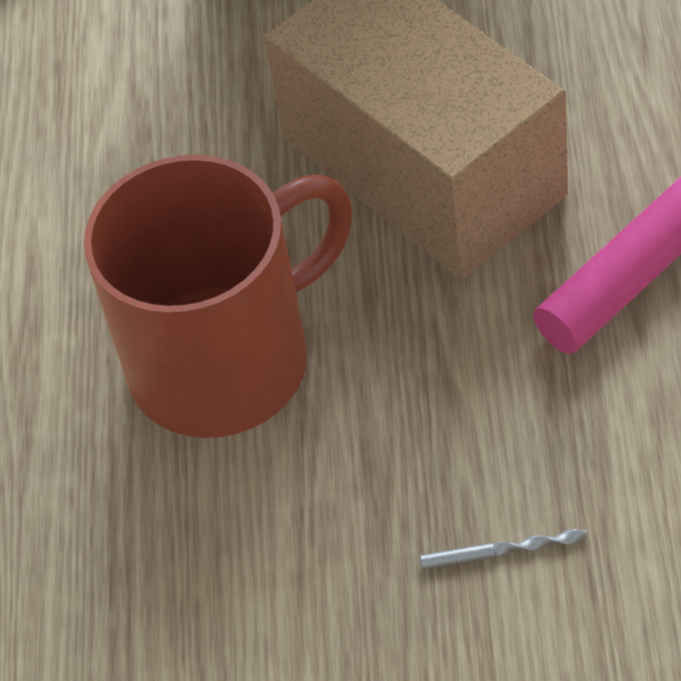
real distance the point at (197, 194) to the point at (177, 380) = 3.2 inches.
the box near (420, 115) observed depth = 35.4 inches.
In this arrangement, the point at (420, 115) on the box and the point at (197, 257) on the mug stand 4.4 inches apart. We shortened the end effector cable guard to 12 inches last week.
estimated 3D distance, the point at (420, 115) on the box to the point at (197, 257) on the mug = 4.4 inches.
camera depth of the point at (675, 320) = 34.5 inches.
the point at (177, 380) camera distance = 32.8 inches.
